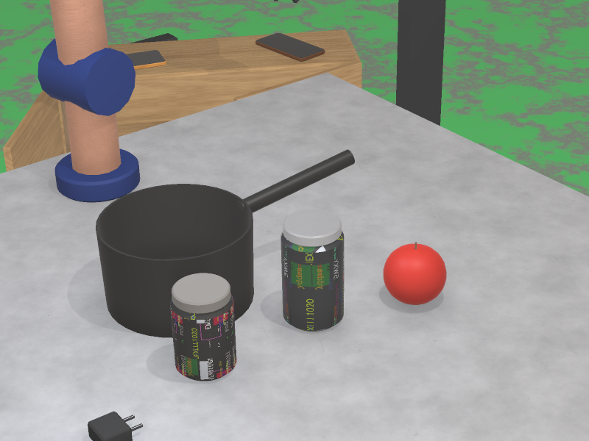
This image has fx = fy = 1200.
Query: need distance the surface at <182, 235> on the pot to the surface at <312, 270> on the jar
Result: 26 cm
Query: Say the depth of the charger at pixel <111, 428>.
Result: 131 cm
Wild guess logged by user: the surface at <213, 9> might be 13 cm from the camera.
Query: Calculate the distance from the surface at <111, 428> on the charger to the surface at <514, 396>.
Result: 46 cm
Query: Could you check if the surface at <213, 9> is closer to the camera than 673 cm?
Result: yes
